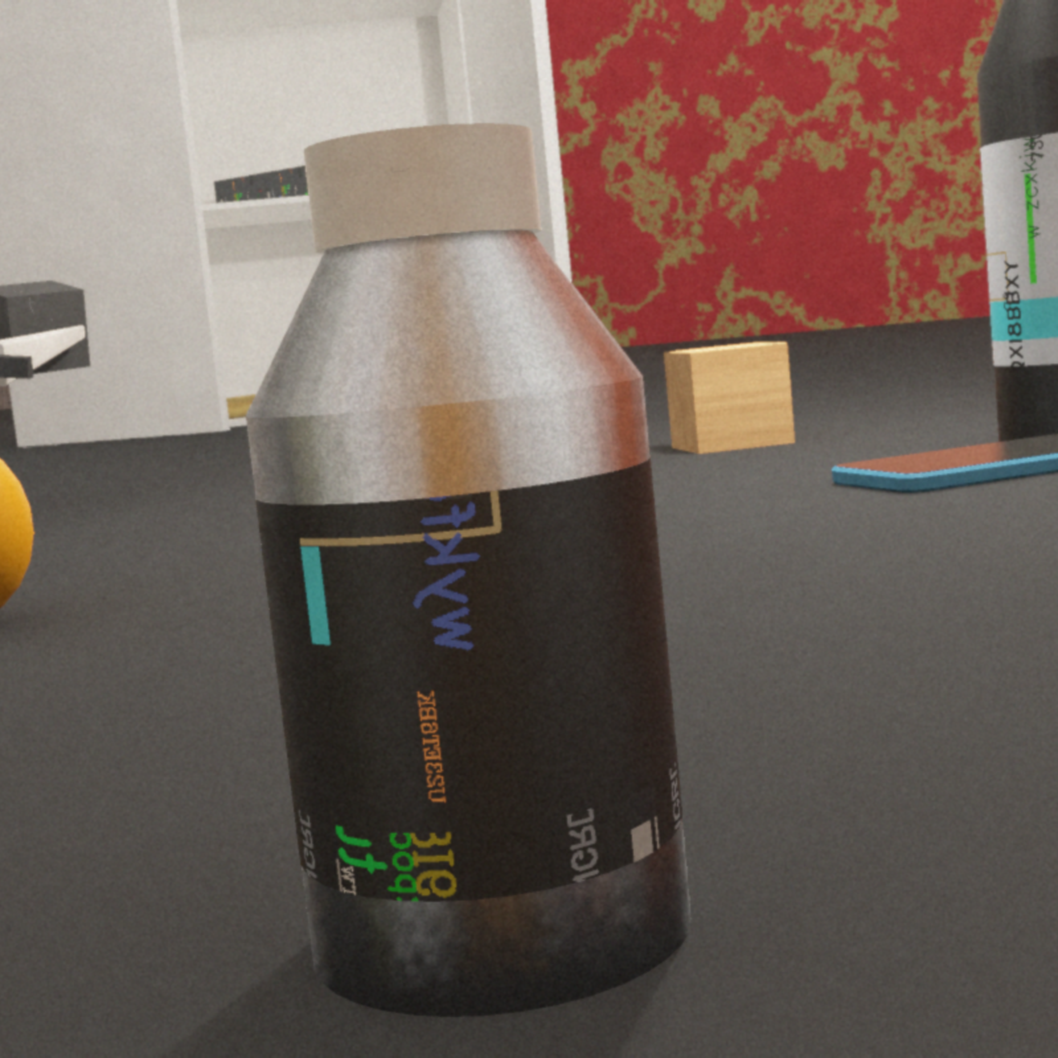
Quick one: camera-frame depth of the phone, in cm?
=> 65.6 cm
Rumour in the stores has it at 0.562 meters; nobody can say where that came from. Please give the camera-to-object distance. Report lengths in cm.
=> 65.6 cm
